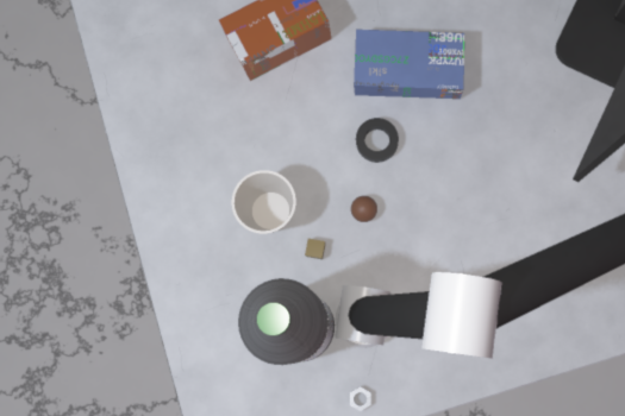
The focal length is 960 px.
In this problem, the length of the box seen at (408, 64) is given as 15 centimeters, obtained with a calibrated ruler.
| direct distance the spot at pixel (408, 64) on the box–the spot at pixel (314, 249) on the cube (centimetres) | 28.6 |
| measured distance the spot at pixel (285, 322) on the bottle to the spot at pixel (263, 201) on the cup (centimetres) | 38.8 |
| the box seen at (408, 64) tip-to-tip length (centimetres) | 15 |
